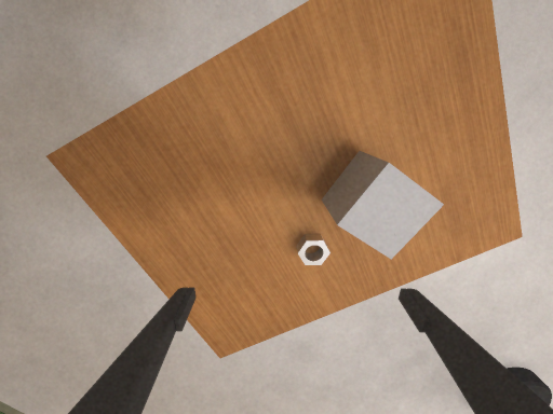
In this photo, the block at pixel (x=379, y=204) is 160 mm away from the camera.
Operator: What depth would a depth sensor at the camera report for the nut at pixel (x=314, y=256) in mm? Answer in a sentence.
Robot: Measured from the camera, the nut at pixel (x=314, y=256) is 226 mm away.
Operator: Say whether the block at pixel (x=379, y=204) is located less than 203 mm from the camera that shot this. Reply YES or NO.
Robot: YES
